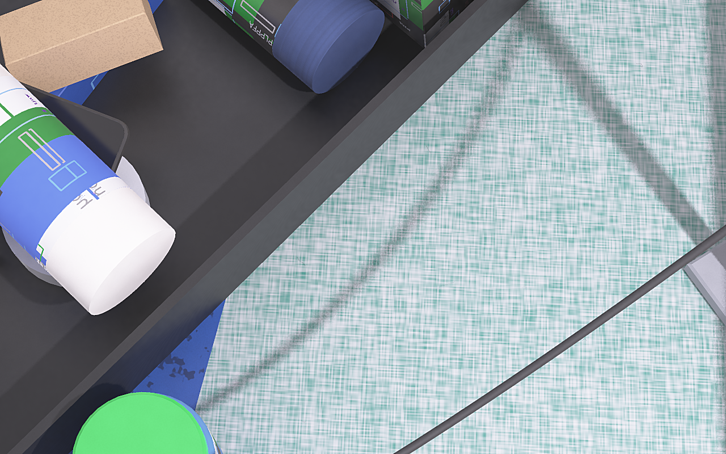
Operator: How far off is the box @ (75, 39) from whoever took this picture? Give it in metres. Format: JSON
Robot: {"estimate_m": 0.92}
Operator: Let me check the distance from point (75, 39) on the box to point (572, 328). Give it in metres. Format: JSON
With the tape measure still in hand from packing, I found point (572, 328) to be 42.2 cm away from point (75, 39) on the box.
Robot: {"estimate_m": 0.422}
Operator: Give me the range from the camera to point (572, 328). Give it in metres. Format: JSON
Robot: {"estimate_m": 0.995}
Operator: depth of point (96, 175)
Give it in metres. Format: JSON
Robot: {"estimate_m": 0.902}
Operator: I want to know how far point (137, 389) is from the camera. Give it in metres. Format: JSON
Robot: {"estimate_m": 0.98}
